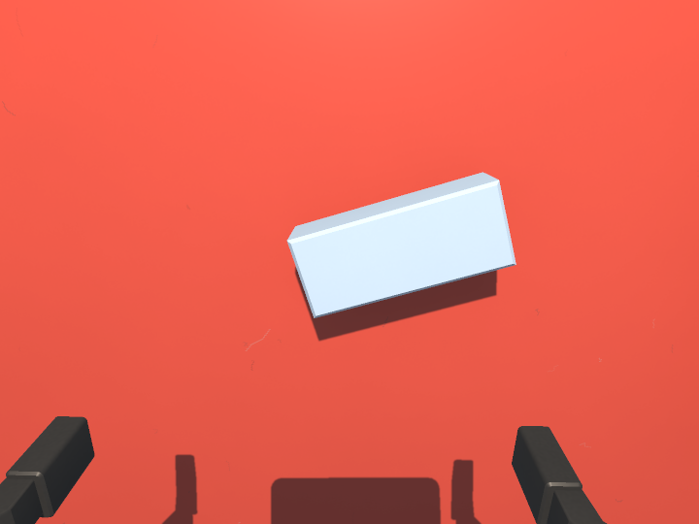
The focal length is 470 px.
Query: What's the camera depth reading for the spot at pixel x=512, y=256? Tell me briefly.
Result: 0.146m, roughly.
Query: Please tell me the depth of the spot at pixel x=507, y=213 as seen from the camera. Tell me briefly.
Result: 0.164m, roughly.
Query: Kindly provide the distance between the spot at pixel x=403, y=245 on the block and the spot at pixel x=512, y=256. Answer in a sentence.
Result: The distance is about 0.034m.
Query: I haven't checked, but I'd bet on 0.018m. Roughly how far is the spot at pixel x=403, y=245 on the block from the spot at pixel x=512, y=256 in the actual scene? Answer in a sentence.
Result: I'd say 0.034m.
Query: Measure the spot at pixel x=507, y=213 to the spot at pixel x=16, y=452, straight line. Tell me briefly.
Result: Around 0.225m.
